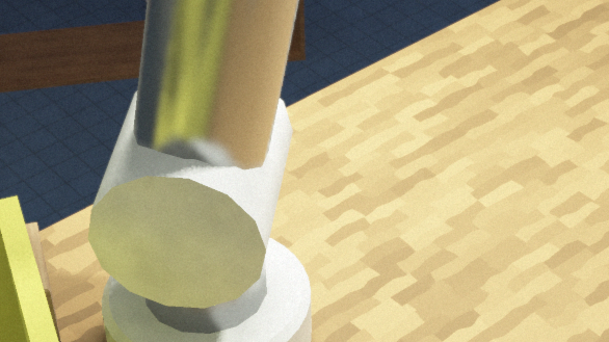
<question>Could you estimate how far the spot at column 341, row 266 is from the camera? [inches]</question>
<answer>about 28.2 inches</answer>
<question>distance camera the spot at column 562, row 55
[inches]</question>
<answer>about 34 inches</answer>
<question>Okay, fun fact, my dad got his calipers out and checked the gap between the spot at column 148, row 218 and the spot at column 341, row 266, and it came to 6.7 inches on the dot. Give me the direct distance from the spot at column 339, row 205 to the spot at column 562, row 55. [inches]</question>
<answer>about 8.1 inches</answer>
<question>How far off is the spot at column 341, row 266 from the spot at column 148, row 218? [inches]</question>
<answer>6.7 inches</answer>
